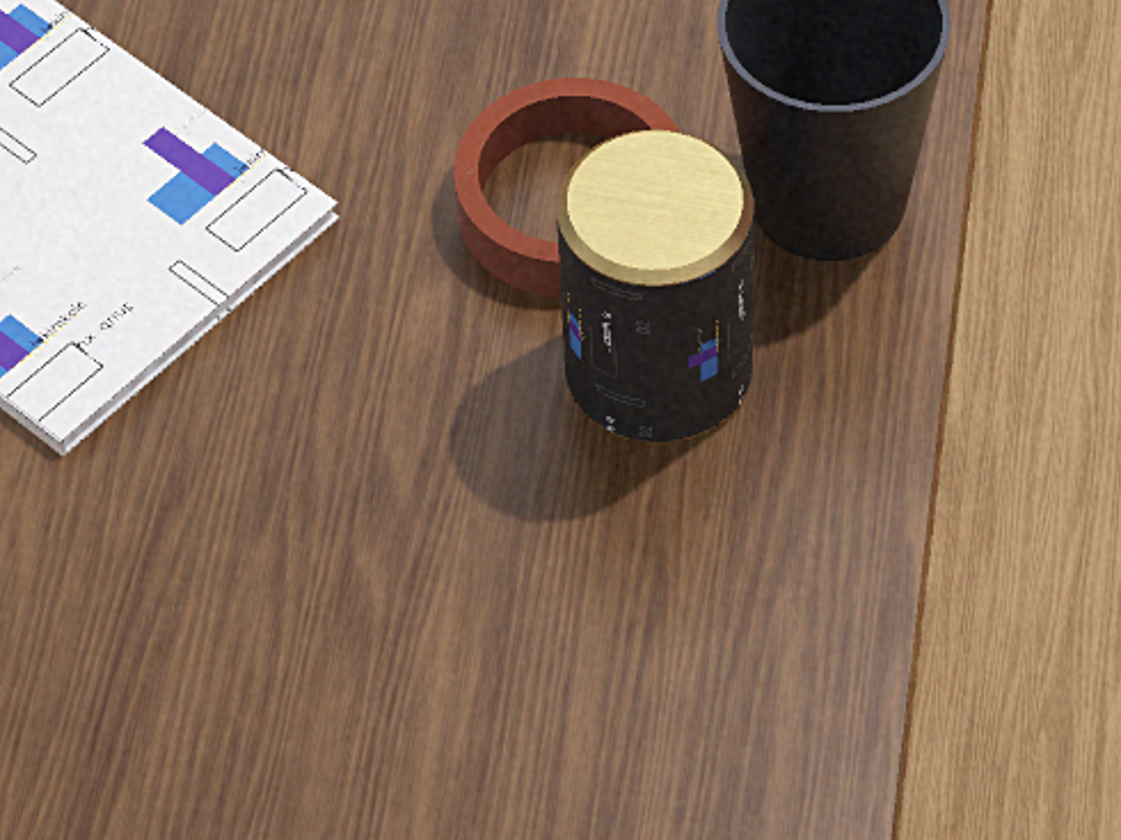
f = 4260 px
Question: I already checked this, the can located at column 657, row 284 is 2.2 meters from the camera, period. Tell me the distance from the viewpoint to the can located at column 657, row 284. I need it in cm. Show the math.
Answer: Depth ≈ 220.0 cm, as given
Answer: 220.0 cm
